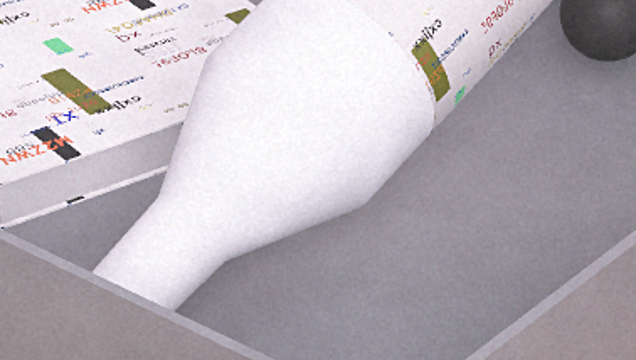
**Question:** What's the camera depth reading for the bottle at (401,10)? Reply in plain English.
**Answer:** Depth: 34.3 in.

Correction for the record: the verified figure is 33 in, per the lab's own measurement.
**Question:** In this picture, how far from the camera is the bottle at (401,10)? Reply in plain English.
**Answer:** Depth: 33 in.

